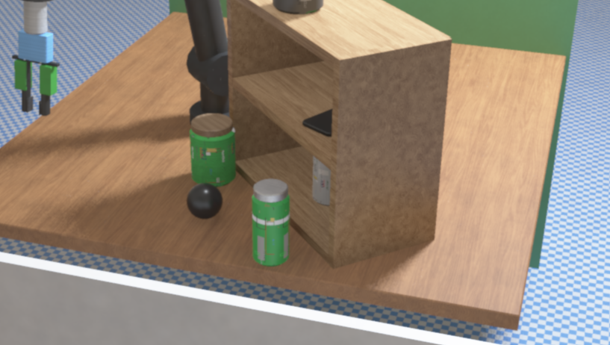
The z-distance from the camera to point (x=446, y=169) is 196 cm.
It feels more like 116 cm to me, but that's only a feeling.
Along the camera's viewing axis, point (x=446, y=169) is 196 cm out.
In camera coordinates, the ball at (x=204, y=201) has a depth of 174 cm.
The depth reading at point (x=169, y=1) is 275 cm.
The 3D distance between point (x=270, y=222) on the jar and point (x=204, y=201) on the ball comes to 19 cm.
